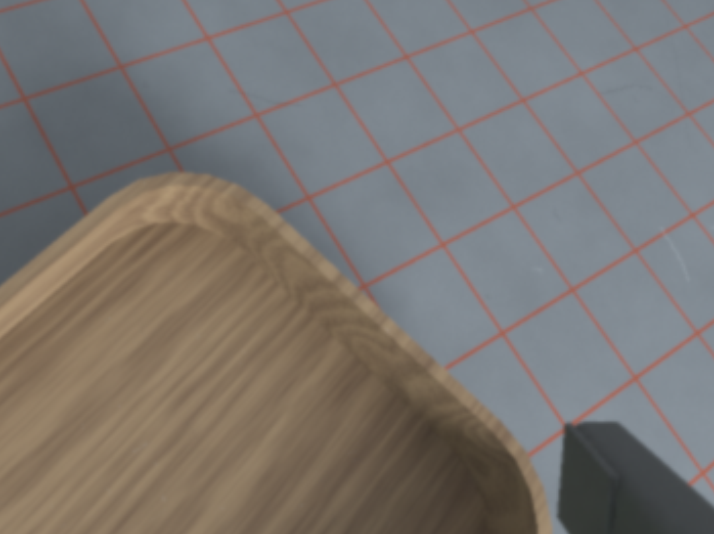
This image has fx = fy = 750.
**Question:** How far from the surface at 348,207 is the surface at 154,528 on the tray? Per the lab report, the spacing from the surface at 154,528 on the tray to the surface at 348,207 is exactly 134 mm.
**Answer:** 134 mm

